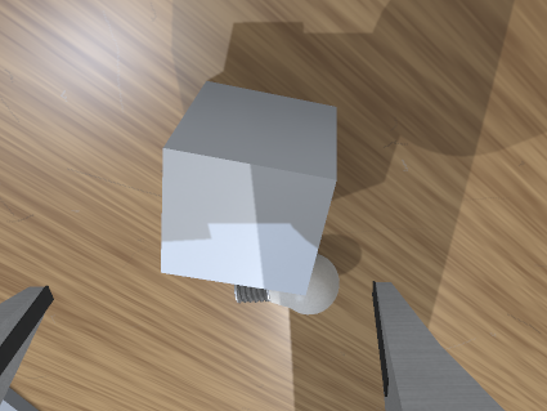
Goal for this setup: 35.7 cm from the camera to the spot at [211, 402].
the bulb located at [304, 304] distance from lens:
17.7 cm
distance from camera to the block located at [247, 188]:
12.1 cm
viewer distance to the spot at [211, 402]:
27 cm
